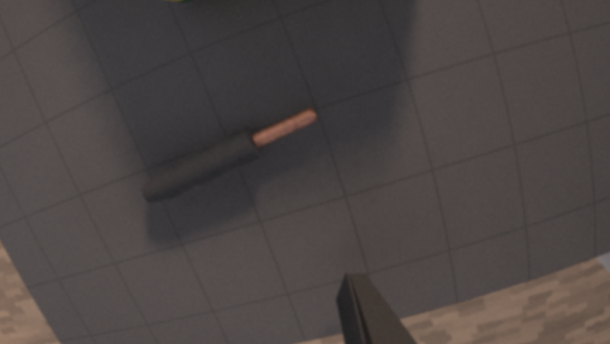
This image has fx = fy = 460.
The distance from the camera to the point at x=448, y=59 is 11.7 cm.
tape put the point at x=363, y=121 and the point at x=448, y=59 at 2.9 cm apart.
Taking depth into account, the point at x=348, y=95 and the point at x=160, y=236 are 7.1 cm apart.
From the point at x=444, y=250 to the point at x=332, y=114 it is 5.3 cm.
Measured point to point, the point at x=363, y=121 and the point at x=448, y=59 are 2.9 cm apart.
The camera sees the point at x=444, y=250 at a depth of 13.3 cm.
